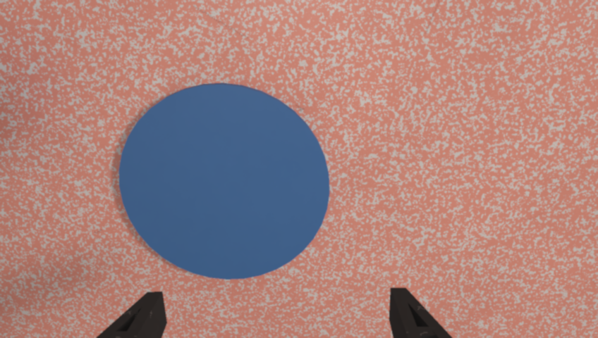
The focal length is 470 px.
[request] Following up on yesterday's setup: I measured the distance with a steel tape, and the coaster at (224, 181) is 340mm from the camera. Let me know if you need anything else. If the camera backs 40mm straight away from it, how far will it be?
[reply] 380mm
